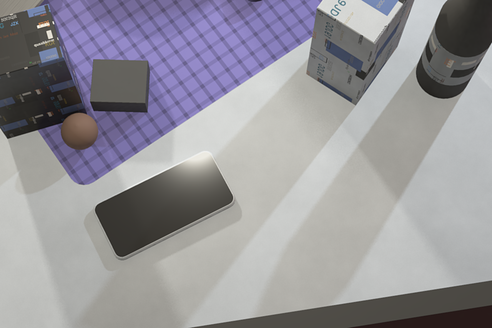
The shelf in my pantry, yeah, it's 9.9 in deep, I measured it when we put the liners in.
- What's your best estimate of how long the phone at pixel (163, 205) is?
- I'd say 5.6 in.
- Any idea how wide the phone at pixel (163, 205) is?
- About 2.7 in across.
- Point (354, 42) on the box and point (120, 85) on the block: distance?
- Looks like 10.5 in.
